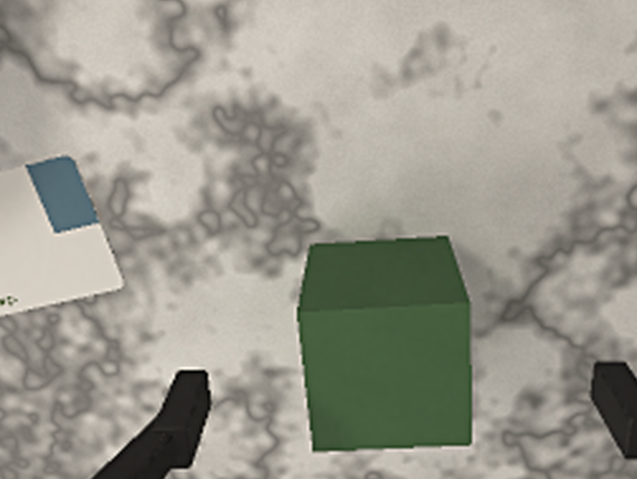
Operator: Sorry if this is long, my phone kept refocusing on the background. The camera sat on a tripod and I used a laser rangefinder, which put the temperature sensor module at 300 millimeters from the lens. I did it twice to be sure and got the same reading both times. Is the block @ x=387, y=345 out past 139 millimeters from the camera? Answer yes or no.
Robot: Yes
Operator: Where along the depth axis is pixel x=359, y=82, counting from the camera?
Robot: 213 millimeters
